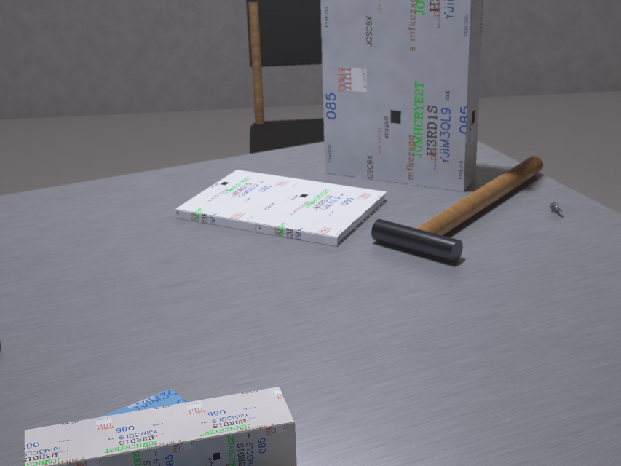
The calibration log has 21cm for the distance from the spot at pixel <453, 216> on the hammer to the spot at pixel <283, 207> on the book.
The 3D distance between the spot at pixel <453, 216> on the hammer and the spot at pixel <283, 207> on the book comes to 21cm.
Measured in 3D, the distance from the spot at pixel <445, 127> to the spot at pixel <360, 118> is 11.7cm.
